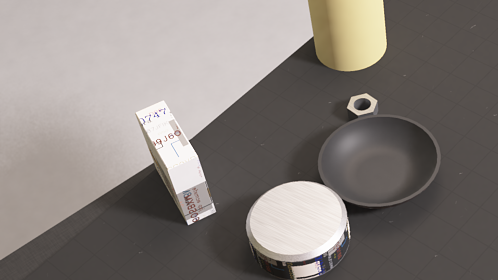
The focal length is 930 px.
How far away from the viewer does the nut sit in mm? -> About 894 millimeters.
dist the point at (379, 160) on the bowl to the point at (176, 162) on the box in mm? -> Looks like 187 millimeters.
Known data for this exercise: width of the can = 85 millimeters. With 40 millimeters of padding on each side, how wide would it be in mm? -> That would be 165 millimeters.
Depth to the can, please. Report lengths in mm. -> The camera is 788 millimeters from the can.
